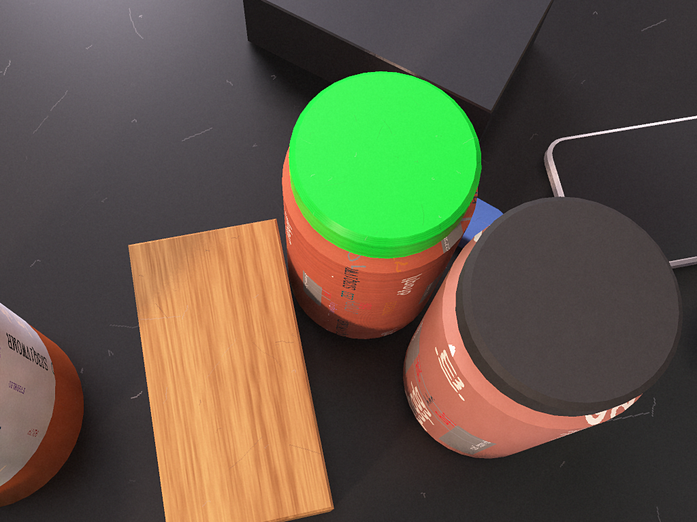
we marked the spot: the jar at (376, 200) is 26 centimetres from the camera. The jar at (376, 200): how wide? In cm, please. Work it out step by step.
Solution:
Depth ≈ 26.0 cm, as given
Edge pixels: (282, 179), (465, 230)
Apparent span = √((465 - 282)² + (230 - 179)²) = 190 px
Focal length ≈ 800 px
Physical span = depth × apparent span / focal length = 26.0 × 190 / 800 = 6.2 cm
